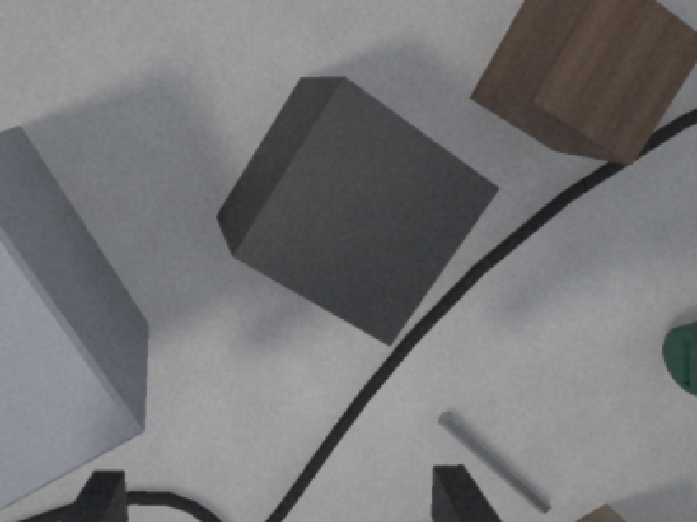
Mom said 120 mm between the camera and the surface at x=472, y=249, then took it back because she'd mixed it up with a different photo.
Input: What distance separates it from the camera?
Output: Around 190 mm.
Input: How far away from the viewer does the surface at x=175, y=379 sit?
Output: Around 175 mm.
